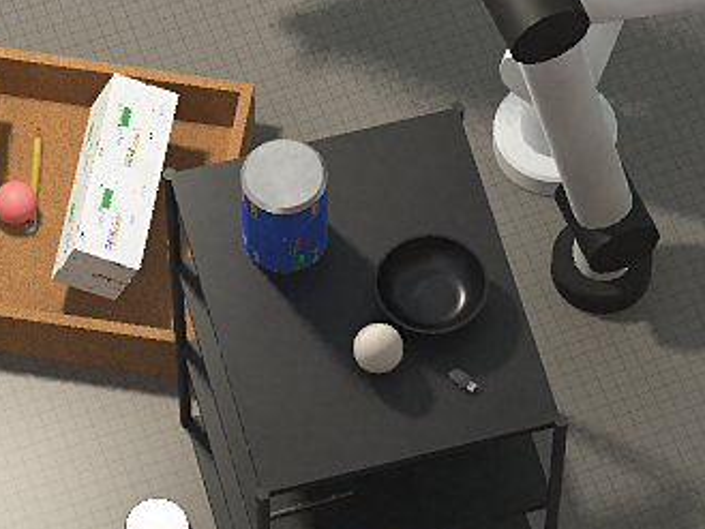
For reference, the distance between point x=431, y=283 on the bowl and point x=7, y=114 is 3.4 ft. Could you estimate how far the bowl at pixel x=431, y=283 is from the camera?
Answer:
That's 16.1 ft.
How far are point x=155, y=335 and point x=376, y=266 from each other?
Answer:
It comes to 2.1 ft.
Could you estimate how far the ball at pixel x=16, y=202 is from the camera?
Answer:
Depth: 18.5 ft.
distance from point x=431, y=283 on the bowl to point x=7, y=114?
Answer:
Straight line: 3.4 ft.
